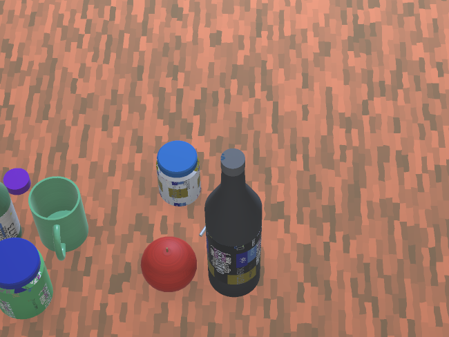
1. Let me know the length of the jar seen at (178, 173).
0.1 m, roughly.
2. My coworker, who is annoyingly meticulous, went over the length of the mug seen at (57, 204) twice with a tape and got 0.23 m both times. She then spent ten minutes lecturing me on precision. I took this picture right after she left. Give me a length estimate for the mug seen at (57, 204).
The answer is 0.23 m.
